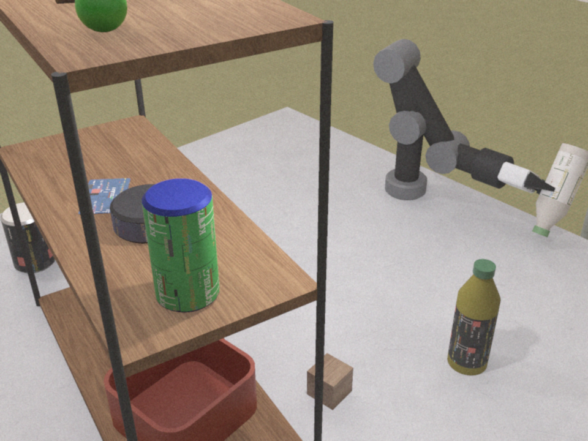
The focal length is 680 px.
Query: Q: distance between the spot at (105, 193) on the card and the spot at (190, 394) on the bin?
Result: 307 mm
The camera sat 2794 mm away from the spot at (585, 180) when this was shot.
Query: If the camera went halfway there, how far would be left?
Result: 1397 mm
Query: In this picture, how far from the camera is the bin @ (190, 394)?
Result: 960 mm
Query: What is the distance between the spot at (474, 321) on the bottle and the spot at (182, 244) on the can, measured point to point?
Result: 496 mm
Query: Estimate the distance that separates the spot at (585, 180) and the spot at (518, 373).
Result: 2012 mm
